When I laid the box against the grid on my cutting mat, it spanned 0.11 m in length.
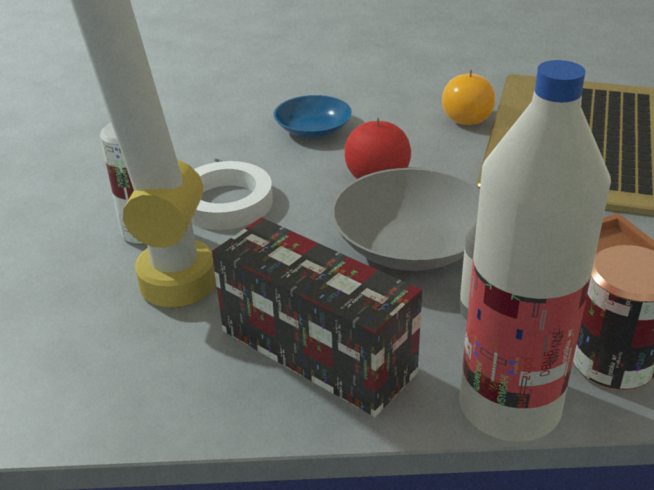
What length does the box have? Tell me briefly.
0.11 m, going by the figure you gave.

